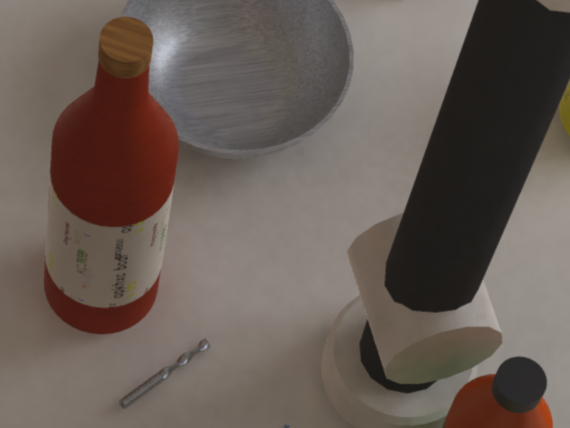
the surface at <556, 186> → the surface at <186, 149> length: 0.9 ft
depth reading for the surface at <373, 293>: 4.8 ft
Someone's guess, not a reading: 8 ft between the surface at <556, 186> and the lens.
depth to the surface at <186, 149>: 5.4 ft
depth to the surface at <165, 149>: 4.6 ft
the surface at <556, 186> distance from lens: 5.4 ft
